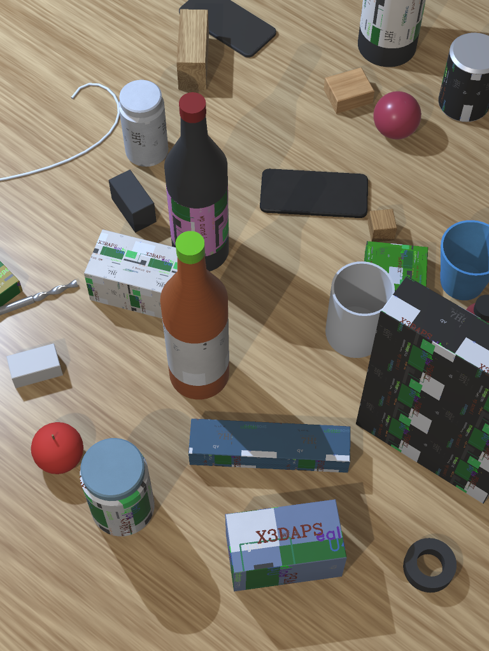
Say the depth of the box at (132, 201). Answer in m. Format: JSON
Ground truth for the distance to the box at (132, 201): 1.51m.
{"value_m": 1.51}

